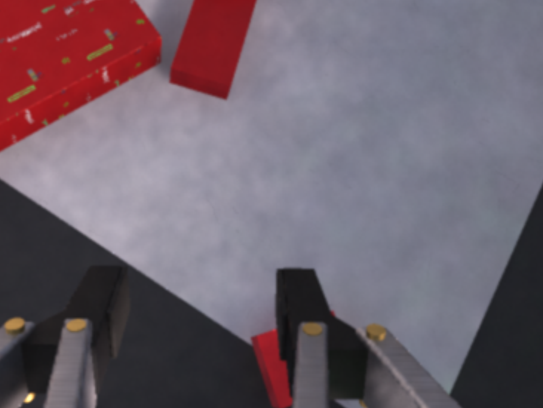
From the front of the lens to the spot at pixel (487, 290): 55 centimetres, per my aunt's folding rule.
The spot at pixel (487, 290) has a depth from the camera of 55 centimetres.
